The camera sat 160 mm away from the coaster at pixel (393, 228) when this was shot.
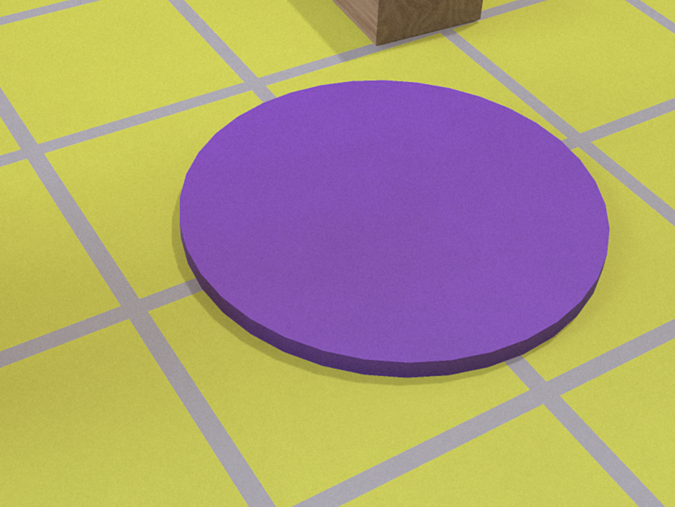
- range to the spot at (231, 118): 183 mm
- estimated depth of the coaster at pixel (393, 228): 160 mm
